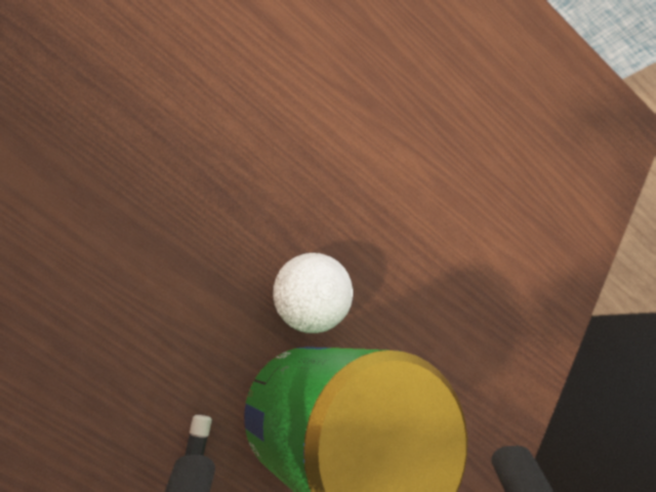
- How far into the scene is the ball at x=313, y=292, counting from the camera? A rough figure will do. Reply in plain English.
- The camera sees the ball at x=313, y=292 at a depth of 26 cm.
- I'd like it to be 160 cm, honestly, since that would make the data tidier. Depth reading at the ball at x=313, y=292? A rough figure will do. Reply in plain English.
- Measured from the camera, the ball at x=313, y=292 is 26 cm away.
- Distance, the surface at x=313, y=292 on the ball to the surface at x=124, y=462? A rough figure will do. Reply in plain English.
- The distance from the surface at x=313, y=292 on the ball to the surface at x=124, y=462 is 13 cm.
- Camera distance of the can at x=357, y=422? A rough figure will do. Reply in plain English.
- Seen from the camera, the can at x=357, y=422 lies at a depth of 19 cm.
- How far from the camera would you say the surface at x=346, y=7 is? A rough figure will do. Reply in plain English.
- Seen from the camera, the surface at x=346, y=7 lies at a depth of 36 cm.
